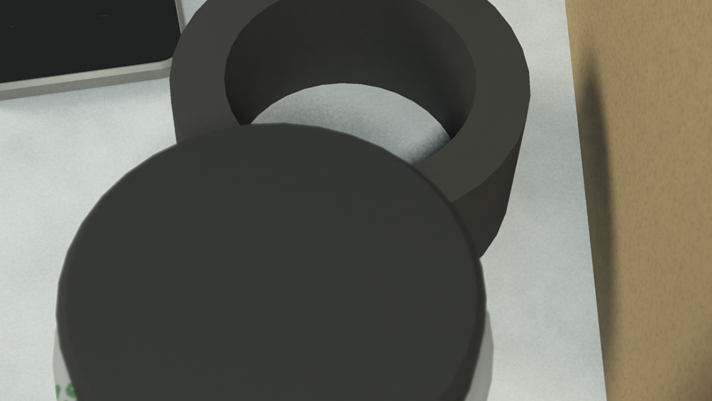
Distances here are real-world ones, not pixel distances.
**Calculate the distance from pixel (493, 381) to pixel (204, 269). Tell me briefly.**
Straight-line distance, pixel (493, 381) to pixel (204, 269): 170 mm.

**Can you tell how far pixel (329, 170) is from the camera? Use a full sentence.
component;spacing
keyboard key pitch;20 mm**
The camera depth at pixel (329, 170) is 249 mm.

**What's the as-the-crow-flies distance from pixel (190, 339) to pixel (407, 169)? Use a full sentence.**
The vector from pixel (190, 339) to pixel (407, 169) has a length of 55 mm.

